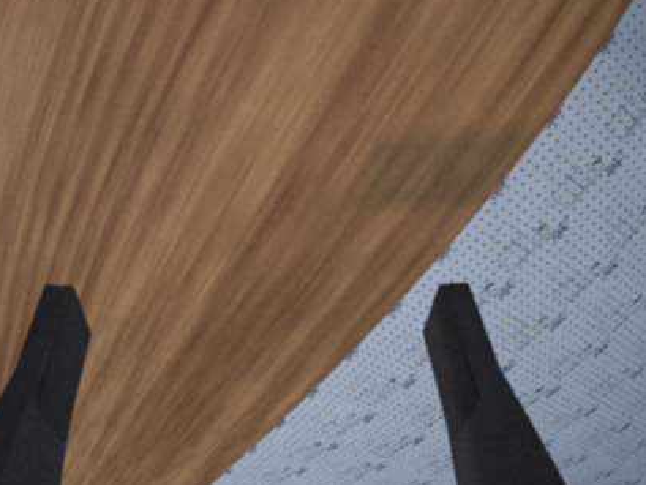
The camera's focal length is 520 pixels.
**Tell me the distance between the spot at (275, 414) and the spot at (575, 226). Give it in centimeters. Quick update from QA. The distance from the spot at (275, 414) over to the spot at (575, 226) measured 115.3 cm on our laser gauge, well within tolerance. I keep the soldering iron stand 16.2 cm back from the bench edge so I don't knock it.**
115.3 cm

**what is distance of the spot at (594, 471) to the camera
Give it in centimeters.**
169.7 cm

